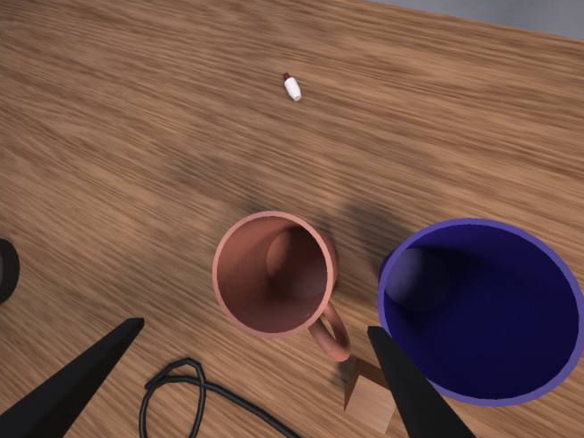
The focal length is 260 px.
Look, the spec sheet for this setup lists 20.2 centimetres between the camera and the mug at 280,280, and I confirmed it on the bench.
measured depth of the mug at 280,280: 20.2 centimetres
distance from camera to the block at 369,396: 16 centimetres
